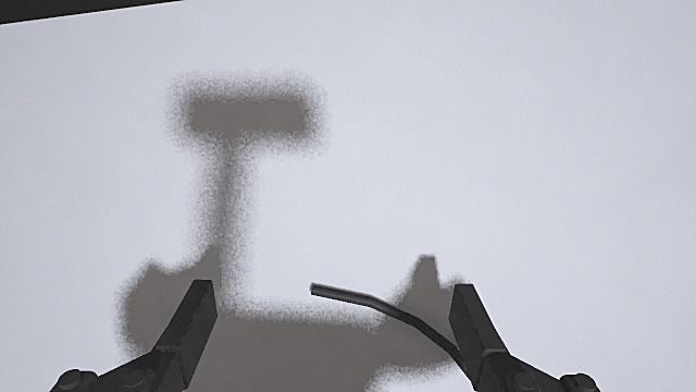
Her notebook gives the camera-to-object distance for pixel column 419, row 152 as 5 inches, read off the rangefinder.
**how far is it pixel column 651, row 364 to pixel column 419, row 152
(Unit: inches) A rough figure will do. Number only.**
4

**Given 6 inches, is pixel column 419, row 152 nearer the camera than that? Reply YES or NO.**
YES

